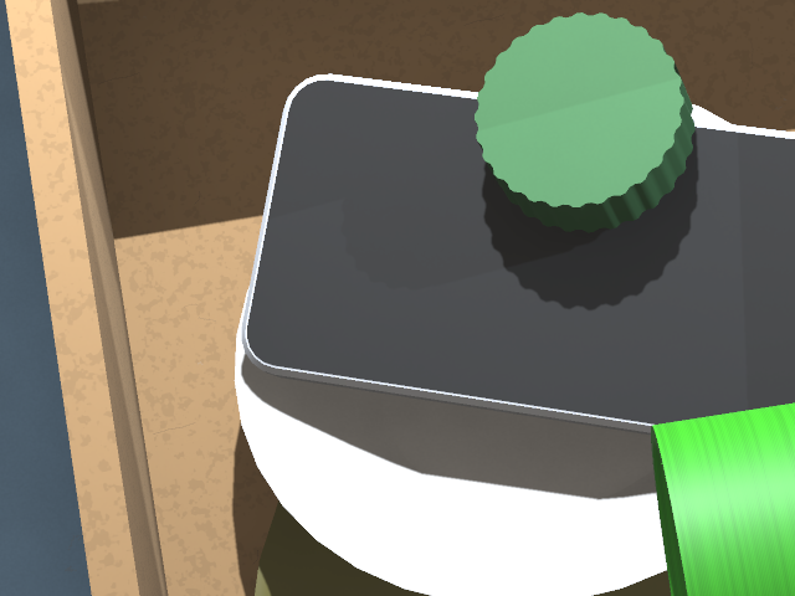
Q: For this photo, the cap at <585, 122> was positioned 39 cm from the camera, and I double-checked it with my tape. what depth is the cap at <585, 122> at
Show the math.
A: Depth = 39.0 cm (your figure)
Answer: 39.0 cm
